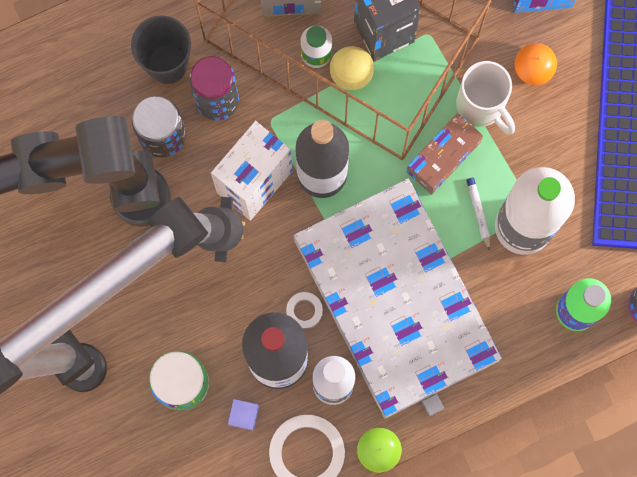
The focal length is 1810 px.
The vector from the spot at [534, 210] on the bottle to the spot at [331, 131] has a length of 0.3 metres.
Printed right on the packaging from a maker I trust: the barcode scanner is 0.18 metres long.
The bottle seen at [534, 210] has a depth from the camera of 2.46 metres.
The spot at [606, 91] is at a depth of 2.74 metres.
